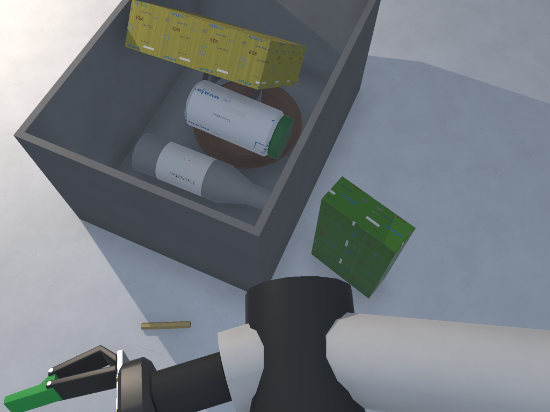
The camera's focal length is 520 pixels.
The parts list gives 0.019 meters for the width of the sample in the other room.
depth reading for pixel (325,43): 0.81 meters.
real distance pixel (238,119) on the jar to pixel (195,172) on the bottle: 0.099 meters.
